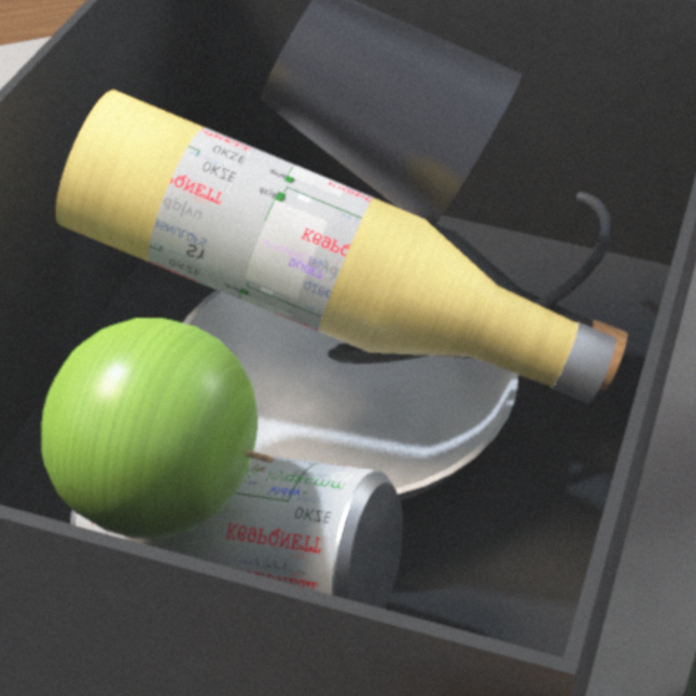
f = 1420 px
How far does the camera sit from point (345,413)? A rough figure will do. ~71cm.
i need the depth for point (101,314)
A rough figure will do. ~76cm.
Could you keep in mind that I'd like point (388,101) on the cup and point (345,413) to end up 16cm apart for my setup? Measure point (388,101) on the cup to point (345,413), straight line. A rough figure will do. ~17cm.
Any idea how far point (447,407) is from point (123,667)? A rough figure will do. ~26cm.
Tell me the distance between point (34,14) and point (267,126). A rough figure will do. ~165cm.
